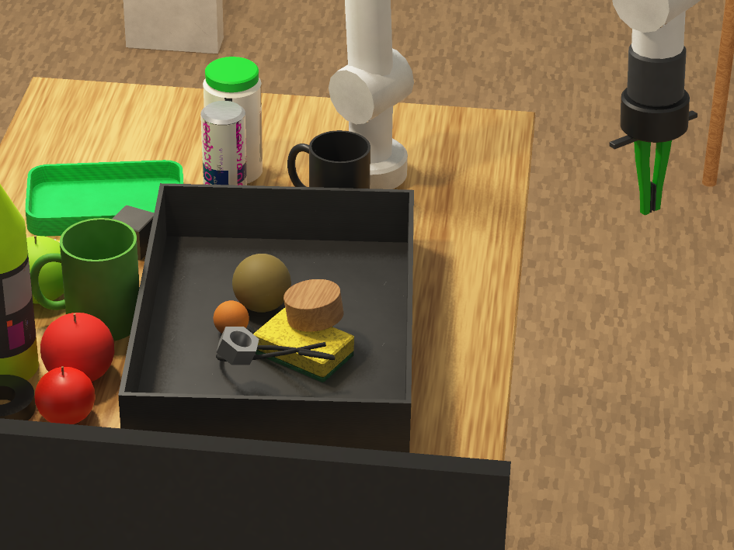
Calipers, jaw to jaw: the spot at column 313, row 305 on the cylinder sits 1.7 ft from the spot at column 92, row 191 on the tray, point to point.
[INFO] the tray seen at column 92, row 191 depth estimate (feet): 10.1
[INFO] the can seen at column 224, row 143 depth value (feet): 9.7
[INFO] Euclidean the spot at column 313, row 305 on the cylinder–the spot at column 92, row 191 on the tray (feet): 1.7
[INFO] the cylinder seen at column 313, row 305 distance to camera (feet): 8.9
